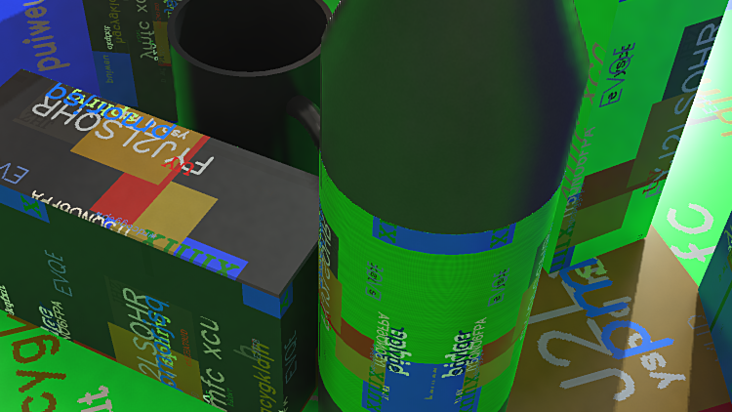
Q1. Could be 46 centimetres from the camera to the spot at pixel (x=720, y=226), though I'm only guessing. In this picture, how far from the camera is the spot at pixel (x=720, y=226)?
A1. 51 centimetres

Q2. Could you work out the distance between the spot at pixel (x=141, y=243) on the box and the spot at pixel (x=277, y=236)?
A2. 5 centimetres

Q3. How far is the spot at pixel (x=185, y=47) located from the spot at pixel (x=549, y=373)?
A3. 22 centimetres

